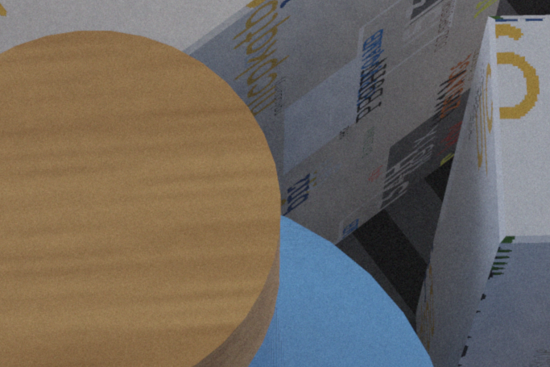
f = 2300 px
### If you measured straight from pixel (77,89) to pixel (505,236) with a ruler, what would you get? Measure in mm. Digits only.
142

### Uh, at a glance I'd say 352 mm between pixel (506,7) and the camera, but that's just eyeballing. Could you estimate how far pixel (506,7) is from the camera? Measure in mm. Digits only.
508

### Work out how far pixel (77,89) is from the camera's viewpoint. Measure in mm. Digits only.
182

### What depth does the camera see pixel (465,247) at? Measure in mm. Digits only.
368

